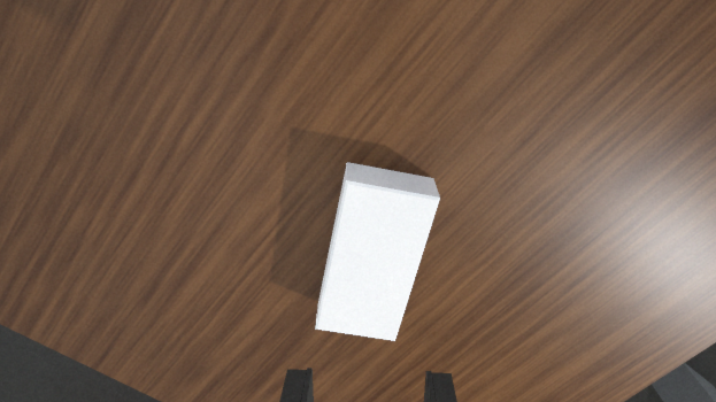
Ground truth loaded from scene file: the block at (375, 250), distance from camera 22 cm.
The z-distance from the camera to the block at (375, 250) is 22 cm.
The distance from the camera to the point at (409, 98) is 21 cm.
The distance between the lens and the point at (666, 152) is 22.2 cm.
